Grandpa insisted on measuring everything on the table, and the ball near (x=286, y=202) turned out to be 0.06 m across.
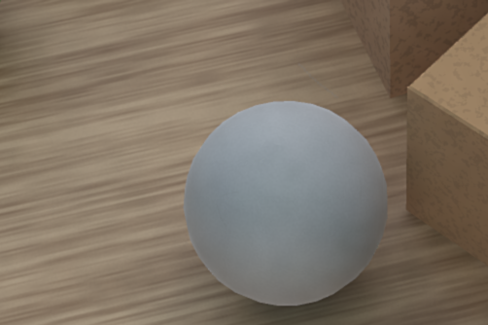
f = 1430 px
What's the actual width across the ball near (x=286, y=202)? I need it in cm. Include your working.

Real span ≈ 6.0 cm (given)
There's nothing to calculate: the width is 6.0 cm.
